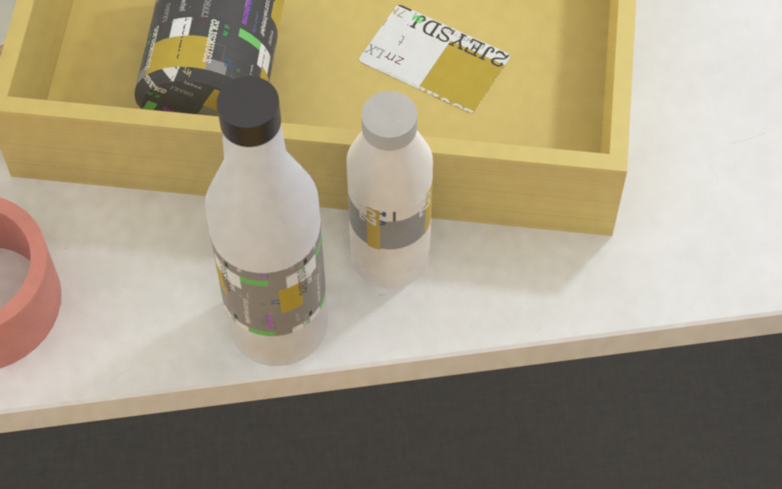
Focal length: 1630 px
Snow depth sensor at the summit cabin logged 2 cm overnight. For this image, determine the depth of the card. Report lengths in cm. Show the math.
Physical size ≈ 8.5 cm
Endpoints: (378, 31), (491, 84)
Size in pixels = √((491 − 378)² + (84 − 31)²) = 125 px
Depth = focal length × physical size / size in pixels = 1630 × 8.5 / 125 = 110.8 cm
